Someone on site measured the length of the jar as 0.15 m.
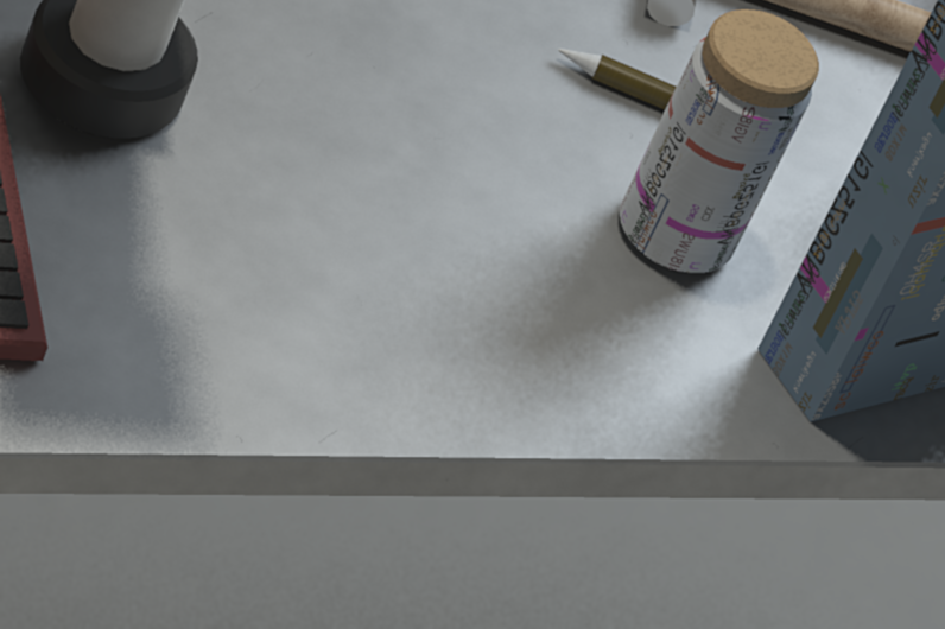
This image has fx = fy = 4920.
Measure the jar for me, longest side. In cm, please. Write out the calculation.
Actual span = 15.0 cm (given)
Answer: 15.0 cm
